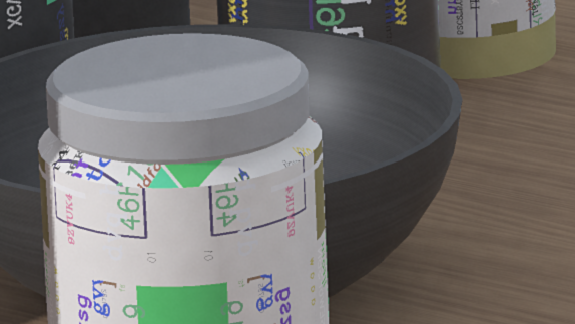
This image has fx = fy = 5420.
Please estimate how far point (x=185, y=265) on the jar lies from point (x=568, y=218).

~0.26 metres

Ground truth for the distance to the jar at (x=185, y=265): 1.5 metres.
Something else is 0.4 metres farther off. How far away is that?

1.9 metres

